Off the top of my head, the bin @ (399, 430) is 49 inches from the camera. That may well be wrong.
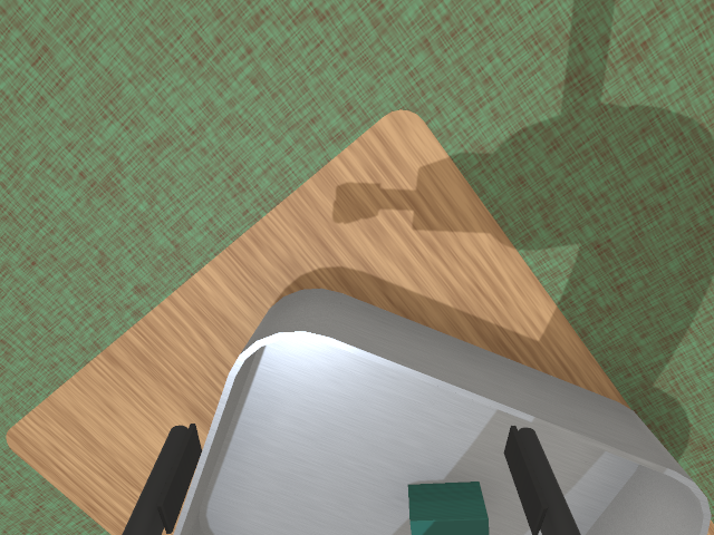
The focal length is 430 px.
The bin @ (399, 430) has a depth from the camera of 12 inches.
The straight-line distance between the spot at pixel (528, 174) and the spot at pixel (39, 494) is 17 inches.
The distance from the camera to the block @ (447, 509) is 11 inches.
